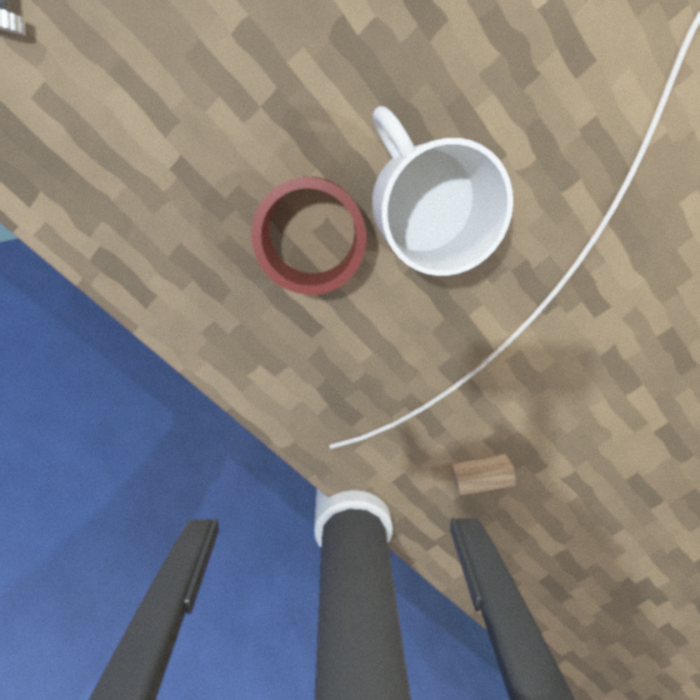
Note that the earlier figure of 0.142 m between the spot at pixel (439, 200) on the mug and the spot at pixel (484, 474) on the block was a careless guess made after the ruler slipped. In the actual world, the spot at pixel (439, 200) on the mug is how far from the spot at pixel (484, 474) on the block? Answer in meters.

They're about 0.287 m apart.

